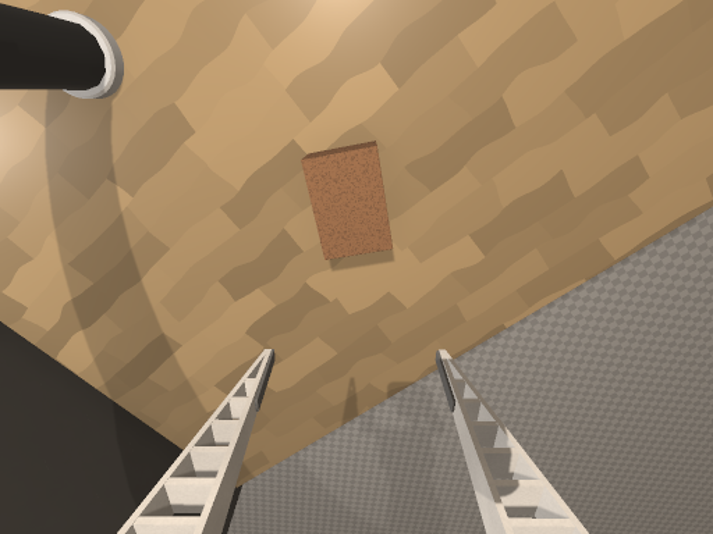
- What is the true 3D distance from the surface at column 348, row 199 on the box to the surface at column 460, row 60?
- approx. 0.212 meters
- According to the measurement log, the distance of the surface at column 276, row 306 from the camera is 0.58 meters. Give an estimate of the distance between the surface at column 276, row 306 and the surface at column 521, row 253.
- approx. 0.385 meters
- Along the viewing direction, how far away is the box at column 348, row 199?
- approx. 0.44 meters
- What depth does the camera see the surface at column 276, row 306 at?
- 0.58 meters
